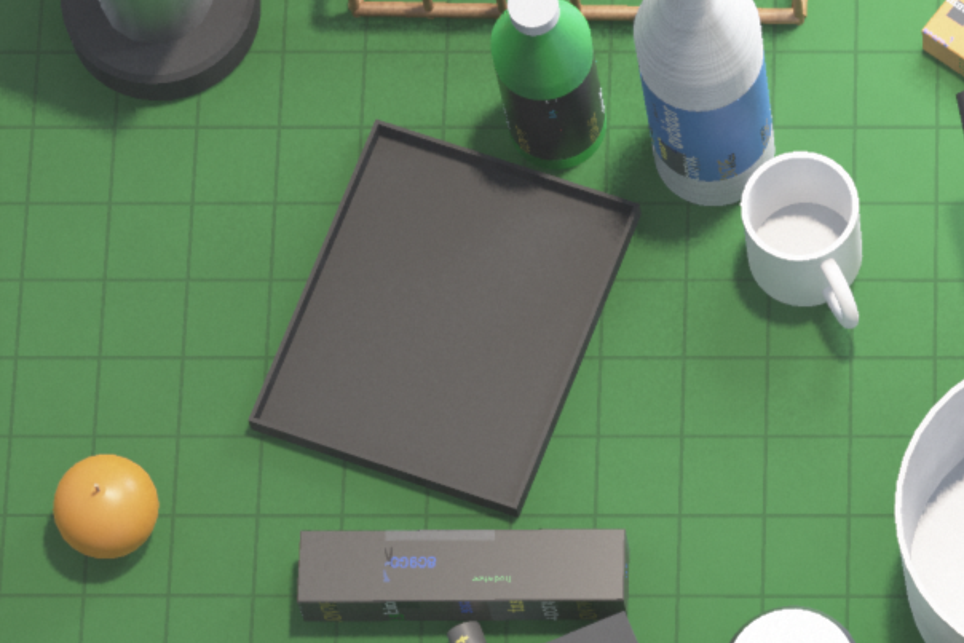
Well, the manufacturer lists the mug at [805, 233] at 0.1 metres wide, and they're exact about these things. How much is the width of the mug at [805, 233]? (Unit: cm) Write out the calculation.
Actual size = 10.0 cm (your figure)
So the width is 10.0 cm.
